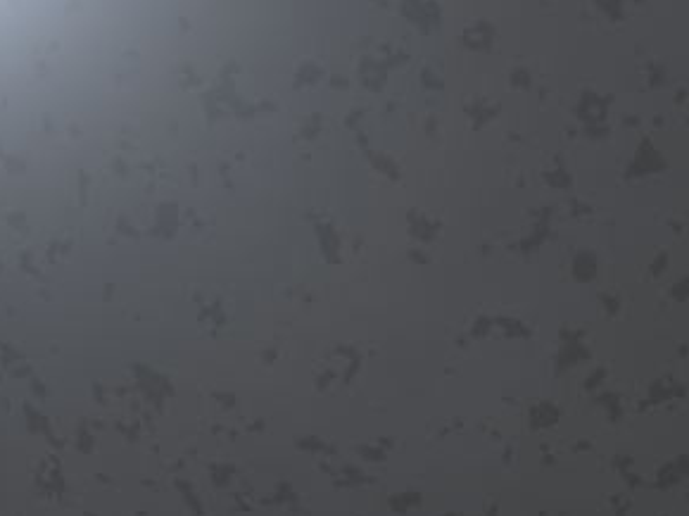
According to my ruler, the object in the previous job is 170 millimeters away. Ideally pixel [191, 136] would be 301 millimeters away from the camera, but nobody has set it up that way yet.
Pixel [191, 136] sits 143 millimeters from the camera.
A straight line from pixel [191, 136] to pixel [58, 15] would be 38 millimeters long.
